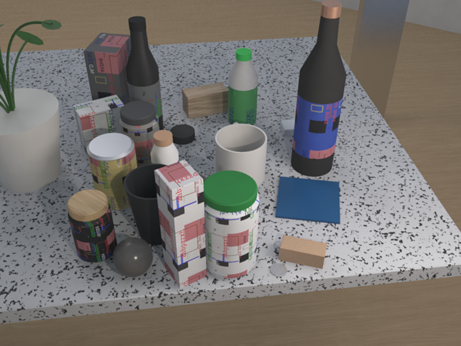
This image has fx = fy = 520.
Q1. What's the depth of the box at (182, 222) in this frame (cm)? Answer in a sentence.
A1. That's 66.5 cm.

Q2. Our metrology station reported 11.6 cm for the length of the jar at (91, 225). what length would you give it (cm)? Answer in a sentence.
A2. No need to estimate: it's 11.6 cm.

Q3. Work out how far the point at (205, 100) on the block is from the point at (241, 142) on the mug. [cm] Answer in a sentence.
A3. It comes to 18.5 cm.

